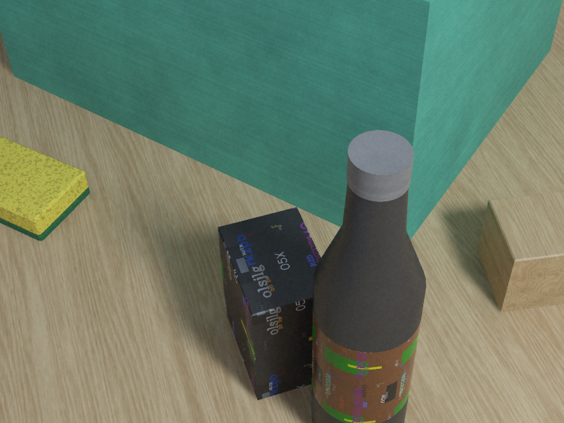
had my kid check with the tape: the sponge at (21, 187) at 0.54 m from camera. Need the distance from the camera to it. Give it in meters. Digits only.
0.54
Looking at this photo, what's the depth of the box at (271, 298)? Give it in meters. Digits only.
0.411
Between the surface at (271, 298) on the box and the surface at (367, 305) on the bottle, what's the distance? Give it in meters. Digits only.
0.072
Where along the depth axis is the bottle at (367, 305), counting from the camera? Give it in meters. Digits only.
0.351
